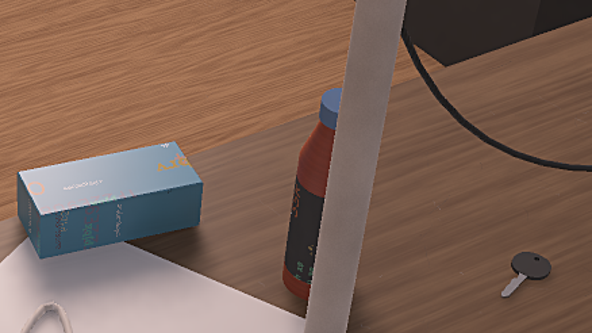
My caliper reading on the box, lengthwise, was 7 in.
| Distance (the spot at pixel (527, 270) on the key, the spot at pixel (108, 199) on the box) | 16.1 in. |
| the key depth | 56.1 in. |
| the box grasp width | 3.4 in. |
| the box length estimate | 7 in. |
